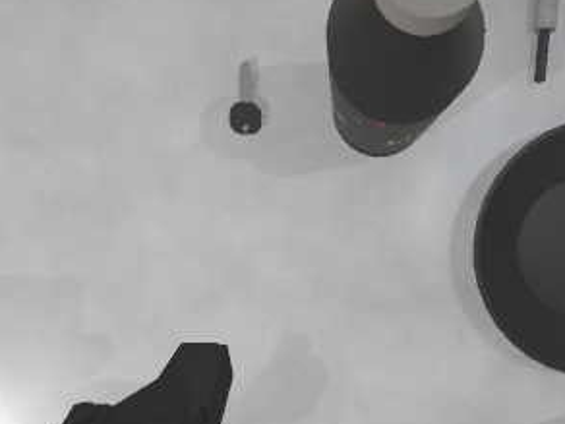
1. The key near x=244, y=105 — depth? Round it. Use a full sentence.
Relative to the camera, the key near x=244, y=105 sits at a depth of 31 cm.
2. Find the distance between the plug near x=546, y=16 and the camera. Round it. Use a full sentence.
The z-distance from the camera to the plug near x=546, y=16 is 28 cm.
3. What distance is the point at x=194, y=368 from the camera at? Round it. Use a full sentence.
The point at x=194, y=368 is at a depth of 11 cm.
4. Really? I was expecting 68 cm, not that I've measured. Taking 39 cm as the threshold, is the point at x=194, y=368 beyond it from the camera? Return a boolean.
false
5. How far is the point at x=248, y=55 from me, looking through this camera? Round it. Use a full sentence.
The camera sees the point at x=248, y=55 at a depth of 31 cm.
